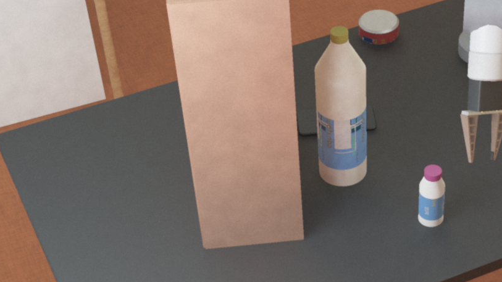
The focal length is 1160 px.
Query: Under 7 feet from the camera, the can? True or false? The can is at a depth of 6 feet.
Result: True.
